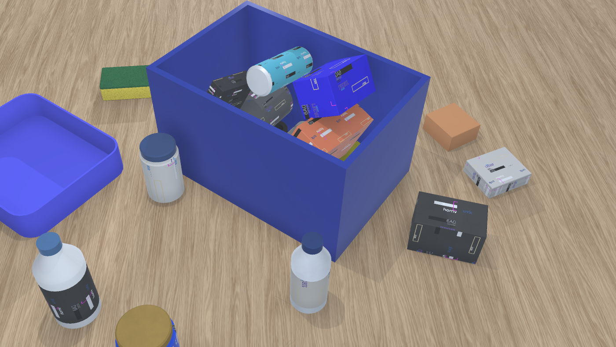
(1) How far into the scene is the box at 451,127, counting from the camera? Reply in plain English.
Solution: Around 1.175 m.
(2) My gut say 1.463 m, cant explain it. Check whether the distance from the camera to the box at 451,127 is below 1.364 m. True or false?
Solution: True
